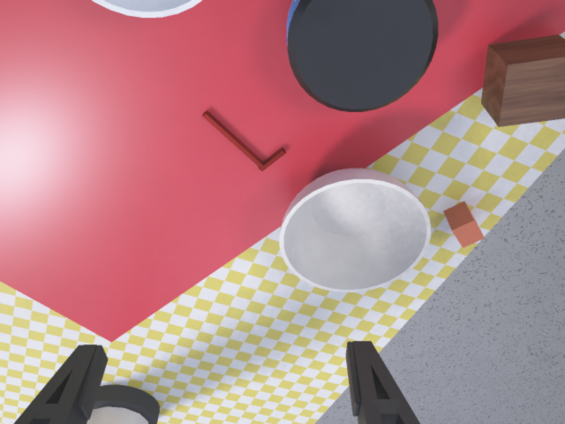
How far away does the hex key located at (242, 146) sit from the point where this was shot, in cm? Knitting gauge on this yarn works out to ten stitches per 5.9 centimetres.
34.1 centimetres.
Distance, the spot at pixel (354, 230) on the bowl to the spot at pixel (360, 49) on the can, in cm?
About 16.4 centimetres apart.
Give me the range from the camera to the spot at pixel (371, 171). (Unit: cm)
Depth: 32.4 centimetres.
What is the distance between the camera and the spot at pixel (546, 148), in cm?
It's roughly 35.2 centimetres from the lens.
